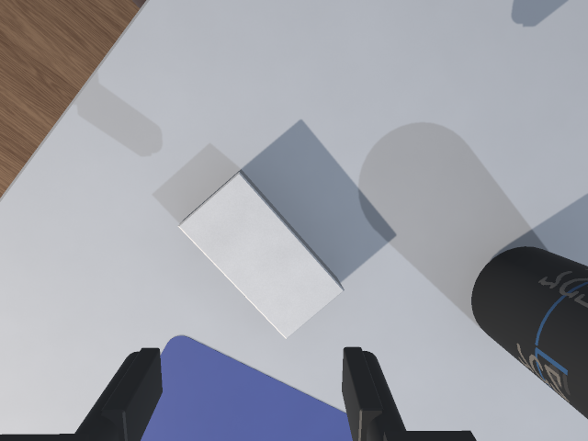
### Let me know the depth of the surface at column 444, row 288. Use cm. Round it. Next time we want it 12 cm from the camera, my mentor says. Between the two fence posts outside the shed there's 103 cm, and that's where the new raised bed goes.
27 cm.

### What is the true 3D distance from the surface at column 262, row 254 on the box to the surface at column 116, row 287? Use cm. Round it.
9 cm.

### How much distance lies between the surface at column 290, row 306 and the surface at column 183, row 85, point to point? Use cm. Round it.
14 cm.

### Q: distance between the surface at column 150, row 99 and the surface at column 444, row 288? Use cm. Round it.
21 cm.

